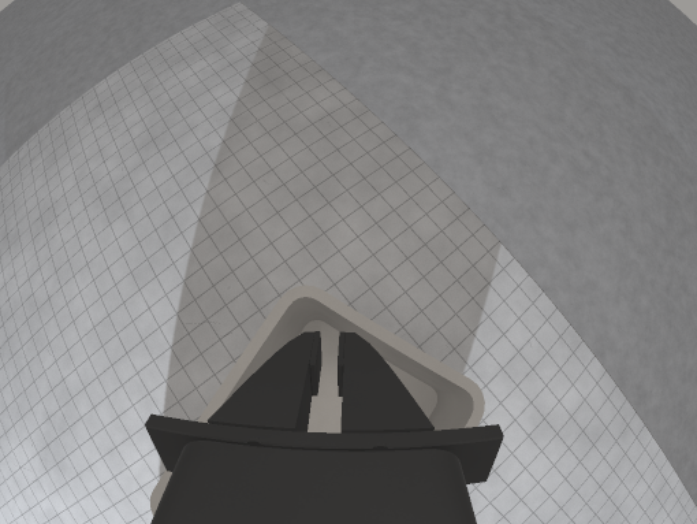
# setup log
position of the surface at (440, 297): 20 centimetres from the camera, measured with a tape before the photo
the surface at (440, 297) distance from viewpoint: 20 centimetres.
